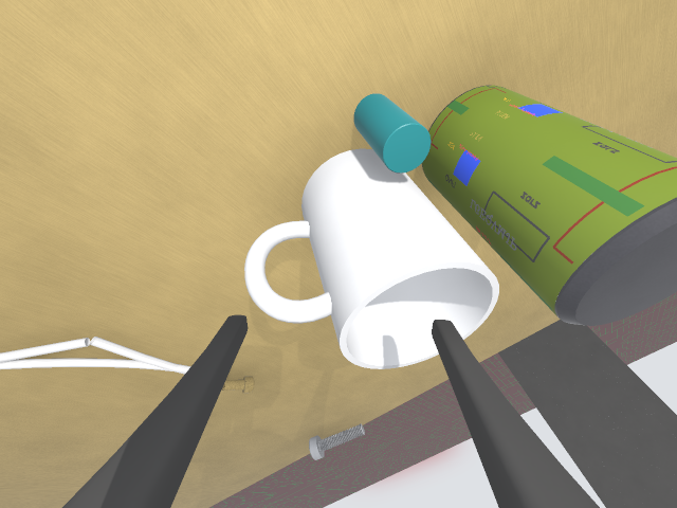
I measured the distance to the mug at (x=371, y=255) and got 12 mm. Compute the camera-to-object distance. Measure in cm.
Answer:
12 mm can't be right. It looks like about 11.9 cm.
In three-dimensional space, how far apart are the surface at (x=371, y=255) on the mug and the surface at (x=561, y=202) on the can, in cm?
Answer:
~6.9 cm
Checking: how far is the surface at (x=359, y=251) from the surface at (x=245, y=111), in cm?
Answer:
~9.3 cm
